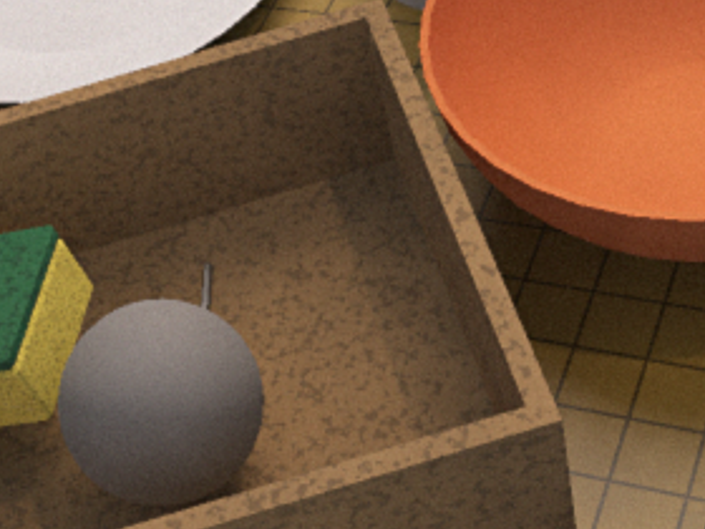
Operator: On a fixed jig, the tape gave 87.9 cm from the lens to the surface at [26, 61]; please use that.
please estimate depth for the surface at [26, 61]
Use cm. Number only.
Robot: 87.9
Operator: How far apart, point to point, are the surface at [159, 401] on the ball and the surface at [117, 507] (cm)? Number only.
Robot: 7.8
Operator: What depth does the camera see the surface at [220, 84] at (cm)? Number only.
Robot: 73.9
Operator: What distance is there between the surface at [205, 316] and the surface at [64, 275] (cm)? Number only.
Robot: 6.7
